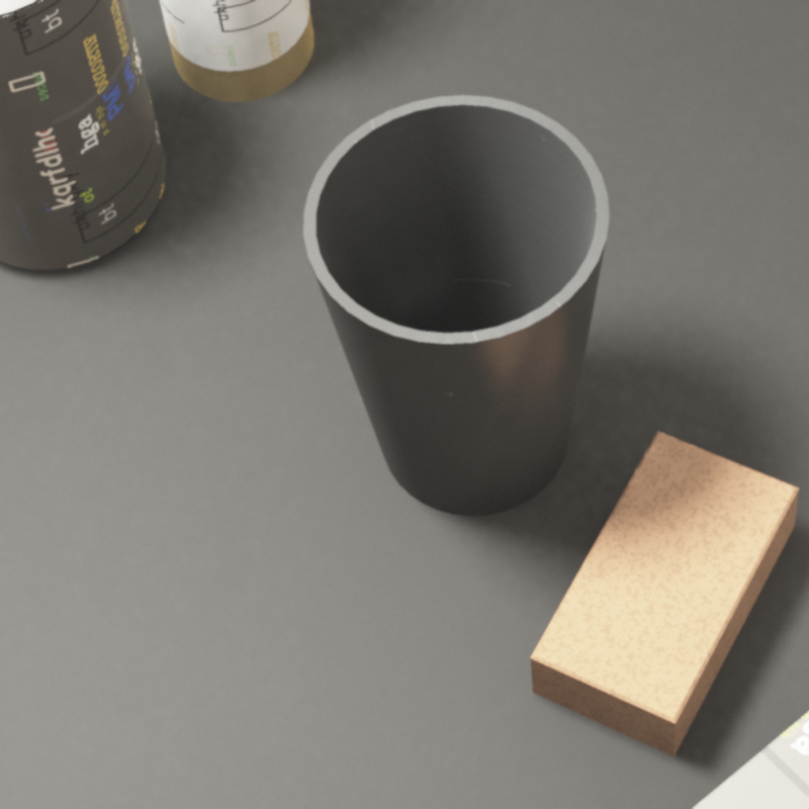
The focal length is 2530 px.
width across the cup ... 7 cm
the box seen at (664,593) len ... 8 cm
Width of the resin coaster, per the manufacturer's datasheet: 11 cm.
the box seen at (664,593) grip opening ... 4 cm
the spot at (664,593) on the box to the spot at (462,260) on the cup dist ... 10 cm
